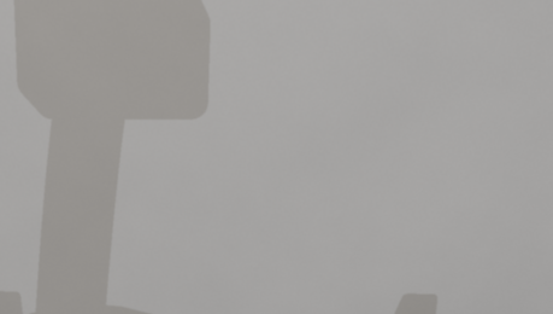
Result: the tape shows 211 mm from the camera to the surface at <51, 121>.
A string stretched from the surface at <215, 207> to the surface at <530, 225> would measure 113 mm.
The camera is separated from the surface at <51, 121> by 211 mm.
